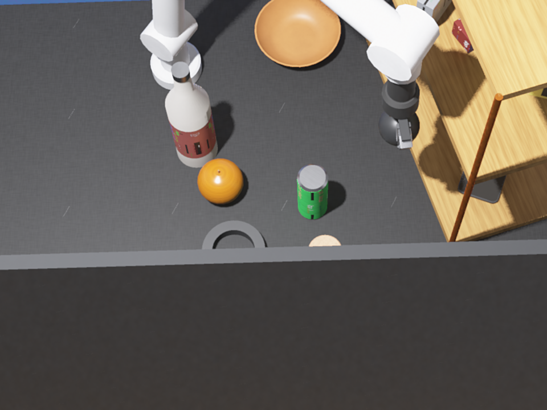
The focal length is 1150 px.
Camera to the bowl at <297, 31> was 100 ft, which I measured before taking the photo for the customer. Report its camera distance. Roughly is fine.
Roughly 7 ft. The 100 ft figure must have the wrong number or unit.
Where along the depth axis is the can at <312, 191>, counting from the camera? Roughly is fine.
I'd say 6 ft.
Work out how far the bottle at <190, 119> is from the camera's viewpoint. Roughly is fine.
6 ft or so.
